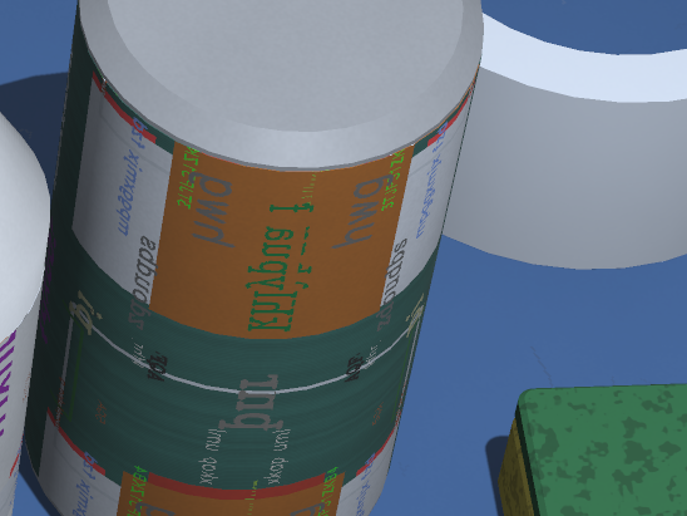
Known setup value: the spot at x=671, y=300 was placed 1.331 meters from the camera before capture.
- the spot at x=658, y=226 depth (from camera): 1.326 meters.
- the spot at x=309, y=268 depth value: 1.156 meters.
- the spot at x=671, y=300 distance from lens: 1.331 meters.
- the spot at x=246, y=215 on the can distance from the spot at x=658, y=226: 0.212 meters.
